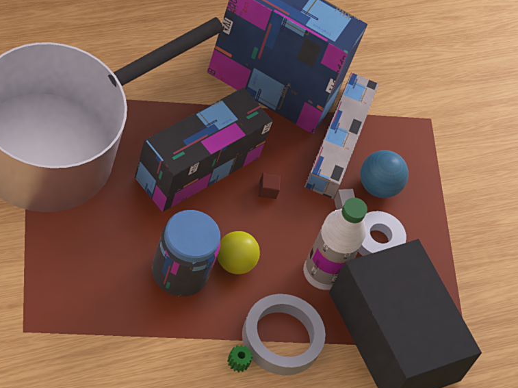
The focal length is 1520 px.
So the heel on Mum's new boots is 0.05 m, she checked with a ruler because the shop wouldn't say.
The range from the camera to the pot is 2.11 m.
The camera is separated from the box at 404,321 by 1.93 m.
